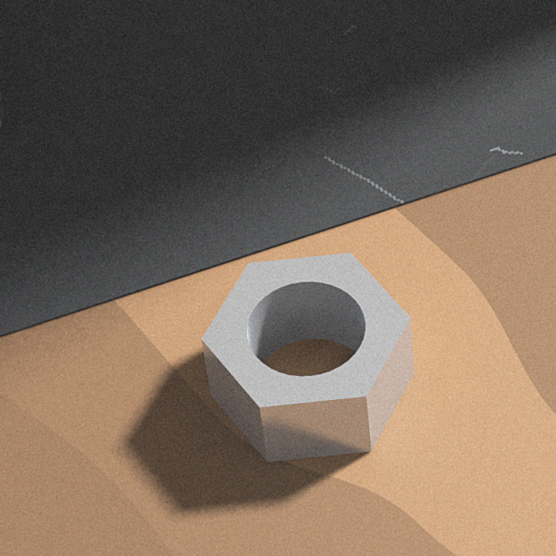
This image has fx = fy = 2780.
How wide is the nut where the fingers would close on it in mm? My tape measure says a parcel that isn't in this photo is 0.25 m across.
36 mm
